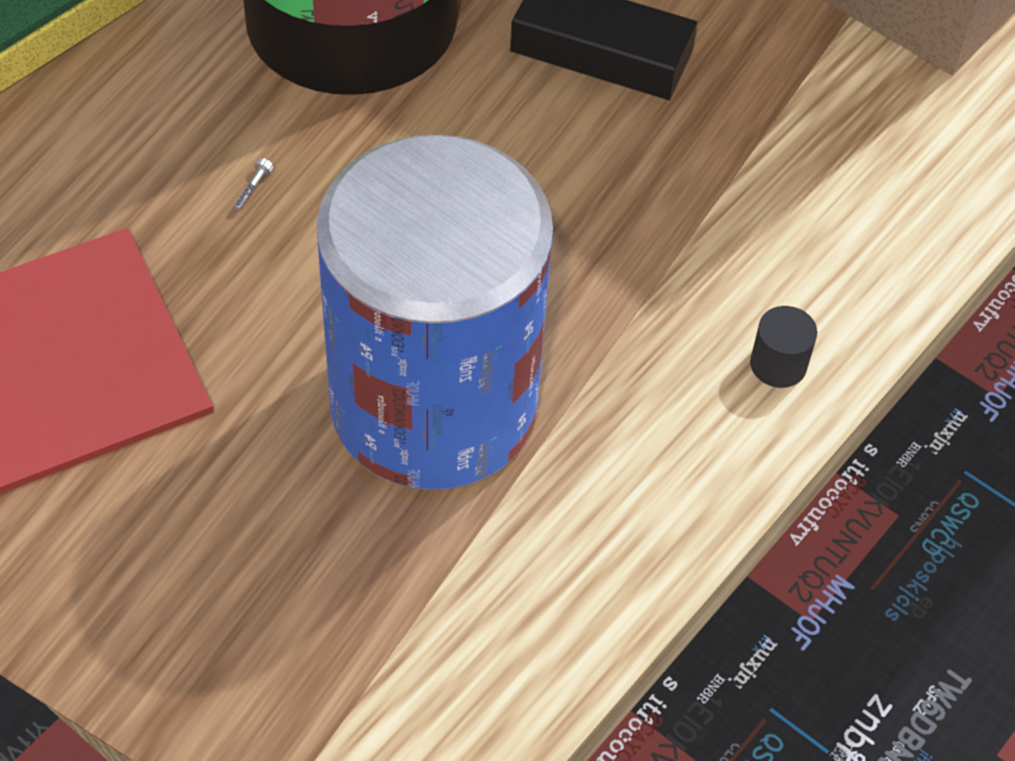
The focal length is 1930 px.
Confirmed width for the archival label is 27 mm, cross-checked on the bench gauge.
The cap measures 20 mm across.
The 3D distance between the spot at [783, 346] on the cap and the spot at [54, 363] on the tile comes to 261 mm.
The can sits 584 mm from the camera.
